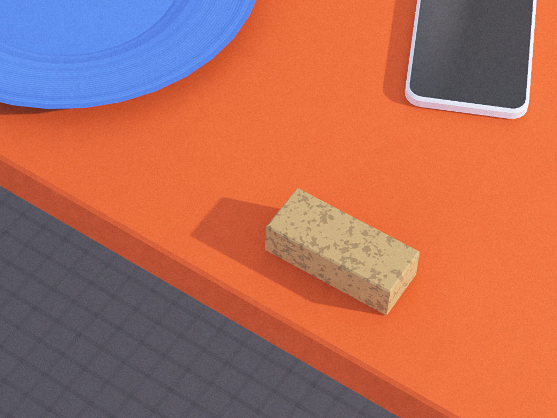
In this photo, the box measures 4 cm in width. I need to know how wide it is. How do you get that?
Physical size ≈ 4.0 cm (from the question)
There's nothing to calculate: the width is 4.0 cm.
